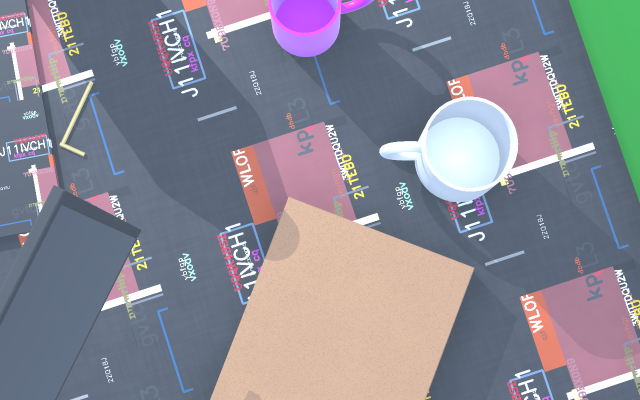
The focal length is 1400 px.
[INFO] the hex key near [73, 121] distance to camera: 137.2cm
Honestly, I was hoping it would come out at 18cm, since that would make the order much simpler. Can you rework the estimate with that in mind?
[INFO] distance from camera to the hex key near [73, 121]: 137.2cm
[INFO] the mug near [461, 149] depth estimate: 136.8cm
